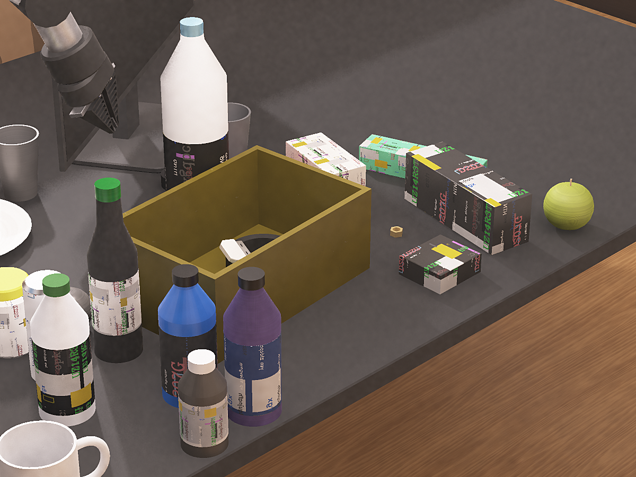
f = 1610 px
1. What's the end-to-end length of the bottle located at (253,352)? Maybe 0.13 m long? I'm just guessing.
~0.19 m
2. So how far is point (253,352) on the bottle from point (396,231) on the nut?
~0.49 m
